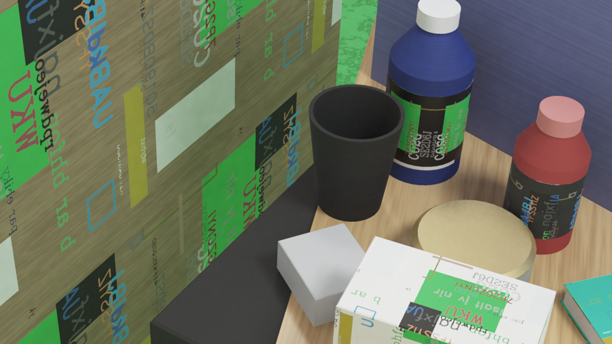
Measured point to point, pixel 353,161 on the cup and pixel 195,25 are 55 centimeters apart.
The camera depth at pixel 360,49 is 238 centimeters.
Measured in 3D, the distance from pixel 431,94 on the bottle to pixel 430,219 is 9 centimeters.
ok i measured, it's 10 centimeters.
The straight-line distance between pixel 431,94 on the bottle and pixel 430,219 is 10 centimeters.
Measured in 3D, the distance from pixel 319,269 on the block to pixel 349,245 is 3 centimeters.
